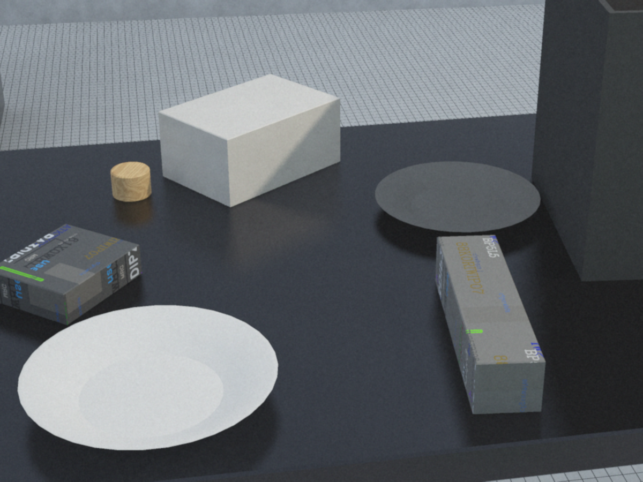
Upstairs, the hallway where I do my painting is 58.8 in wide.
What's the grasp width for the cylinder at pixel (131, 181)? The physical width of the cylinder at pixel (131, 181) comes out to 1.4 in.
